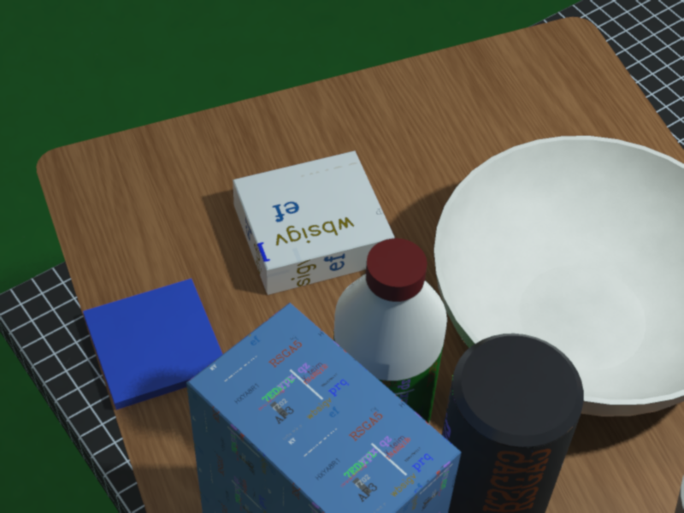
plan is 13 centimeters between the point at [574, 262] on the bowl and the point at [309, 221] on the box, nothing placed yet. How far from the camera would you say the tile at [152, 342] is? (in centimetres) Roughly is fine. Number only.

79

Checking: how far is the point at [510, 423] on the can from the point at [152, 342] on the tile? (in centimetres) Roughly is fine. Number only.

25

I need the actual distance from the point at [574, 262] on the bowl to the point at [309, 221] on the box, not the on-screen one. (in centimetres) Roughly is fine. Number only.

17

